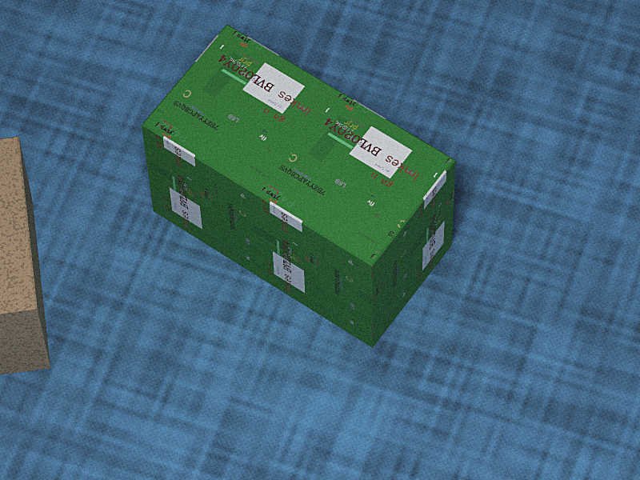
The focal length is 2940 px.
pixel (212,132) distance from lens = 1.25 m.
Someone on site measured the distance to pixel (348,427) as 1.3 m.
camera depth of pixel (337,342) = 1.32 m.
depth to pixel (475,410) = 1.3 m.
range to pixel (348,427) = 1.3 m.
